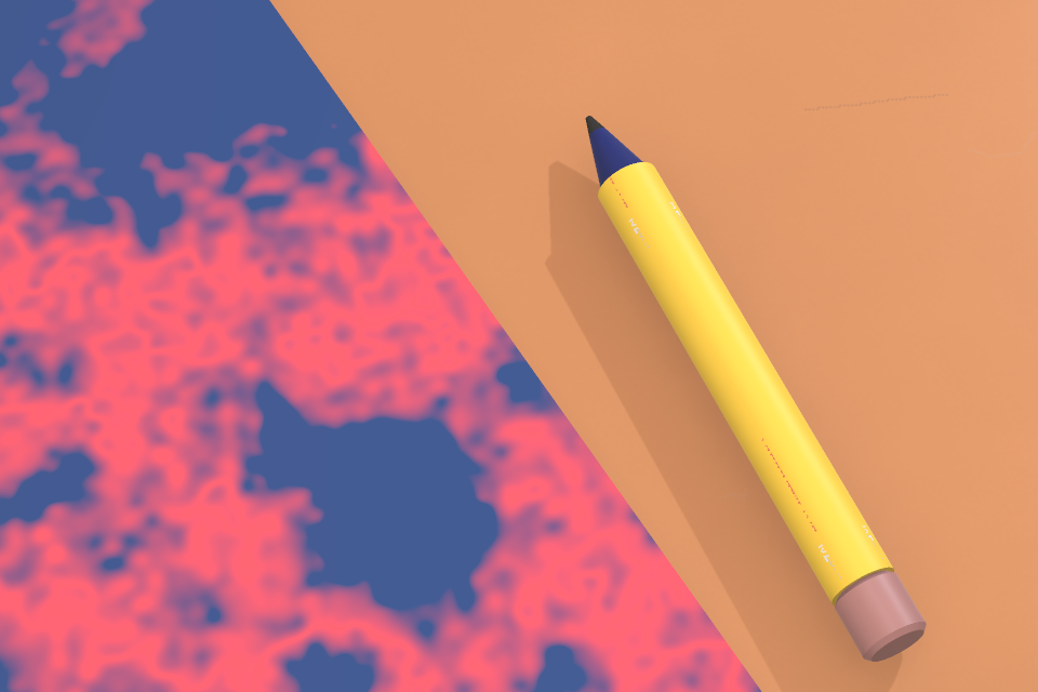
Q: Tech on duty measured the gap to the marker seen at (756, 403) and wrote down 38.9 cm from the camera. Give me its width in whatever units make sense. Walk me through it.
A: Depth: about 38.9 cm, as given
Edges: (716, 400), (773, 367)
Apparent size = sqrt((773 - 716)^2 + (400 - 367)^2) = 66 px
Focal length: about 2180 px
Actual size = depth * apparent size / focal length = 38.9 * 66 / 2180 = 1.2 cm
